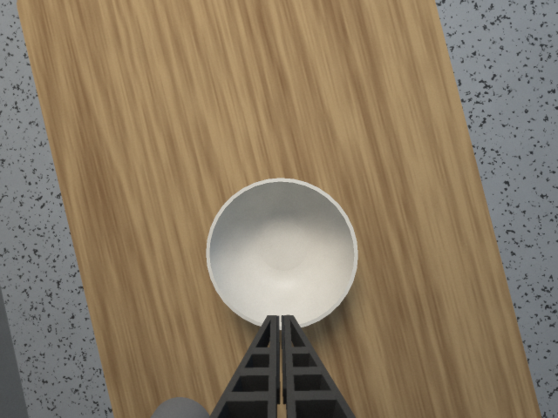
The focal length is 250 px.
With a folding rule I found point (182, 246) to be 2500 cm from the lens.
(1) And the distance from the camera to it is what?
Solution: 2500 cm can't be right. It looks like about 26 cm.
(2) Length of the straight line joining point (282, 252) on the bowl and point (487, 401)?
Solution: 24.5 cm.
